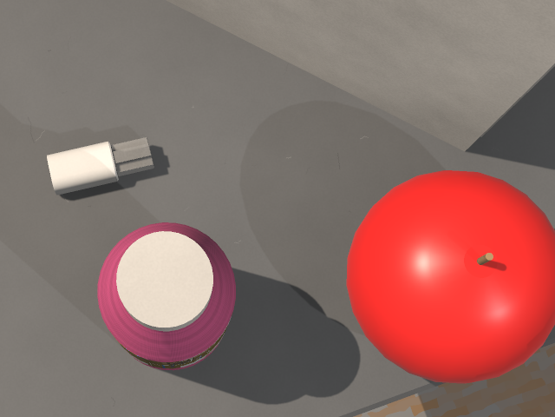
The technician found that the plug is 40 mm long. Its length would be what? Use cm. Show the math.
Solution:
Actual span = 4.0 cm (given)
No estimate is needed, so the answer is 4.0 cm.
